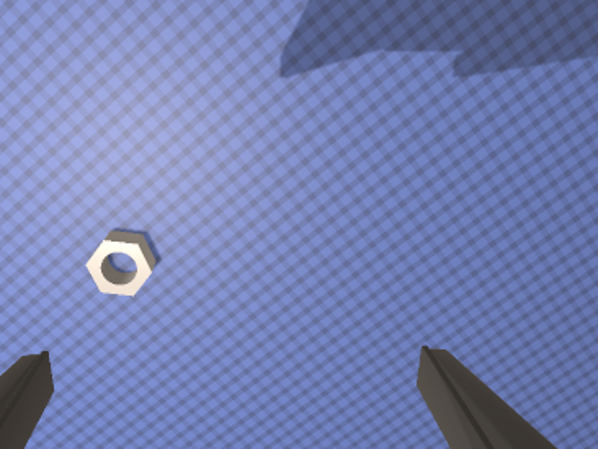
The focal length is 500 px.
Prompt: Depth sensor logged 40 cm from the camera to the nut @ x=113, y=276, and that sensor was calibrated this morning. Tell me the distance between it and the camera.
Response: Using the given value, 40 cm.

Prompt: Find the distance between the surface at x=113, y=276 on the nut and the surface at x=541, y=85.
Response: 37.6 cm

